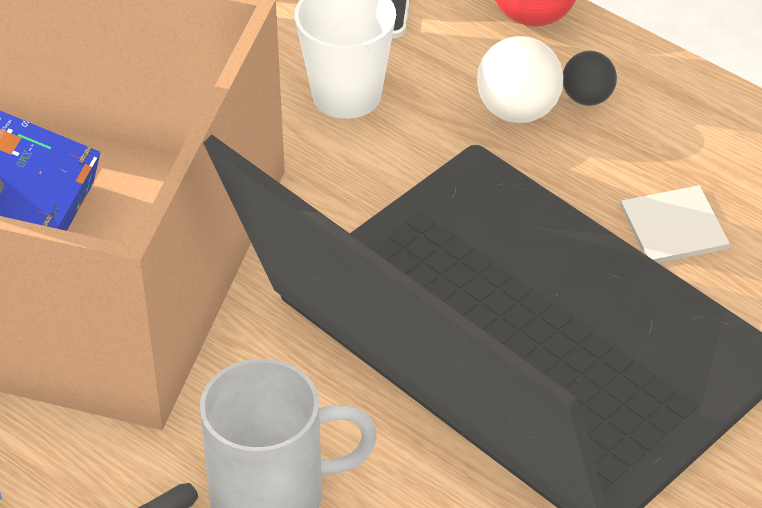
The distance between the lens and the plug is 1.35 m.
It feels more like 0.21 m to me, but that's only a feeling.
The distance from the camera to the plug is 1.35 m.
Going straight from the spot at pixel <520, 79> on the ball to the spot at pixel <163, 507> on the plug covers 0.44 m.
